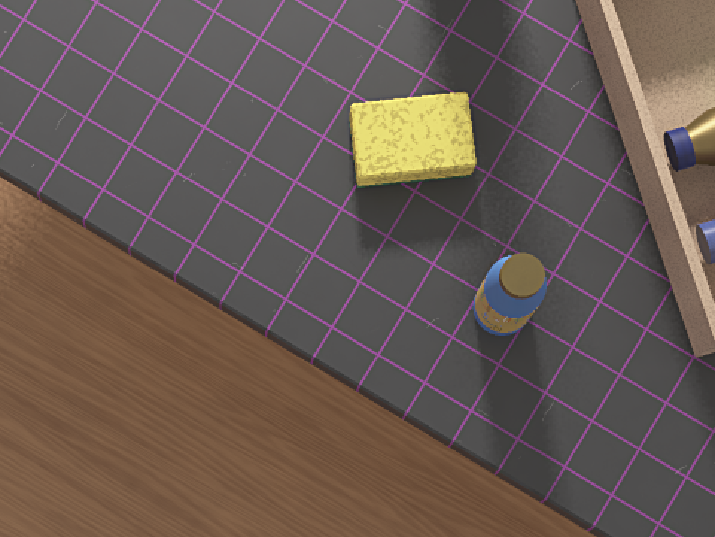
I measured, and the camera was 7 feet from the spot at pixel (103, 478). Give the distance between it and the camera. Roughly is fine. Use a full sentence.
The range from the camera to the spot at pixel (103, 478) is 7 feet.
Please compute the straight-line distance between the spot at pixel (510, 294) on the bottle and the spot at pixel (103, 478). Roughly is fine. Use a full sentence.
The distance from the spot at pixel (510, 294) on the bottle to the spot at pixel (103, 478) is 2 feet.
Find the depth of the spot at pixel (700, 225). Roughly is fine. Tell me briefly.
The depth of the spot at pixel (700, 225) is 5 feet.
